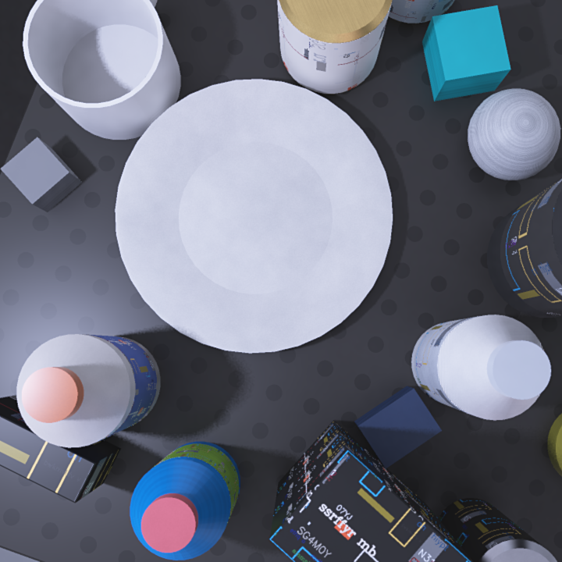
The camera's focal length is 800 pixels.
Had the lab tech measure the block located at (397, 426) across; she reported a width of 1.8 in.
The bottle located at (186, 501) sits 17.6 in from the camera.
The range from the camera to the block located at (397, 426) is 21.7 in.
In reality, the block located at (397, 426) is 1.8 in wide.
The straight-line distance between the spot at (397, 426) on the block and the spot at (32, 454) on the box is 9.4 in.
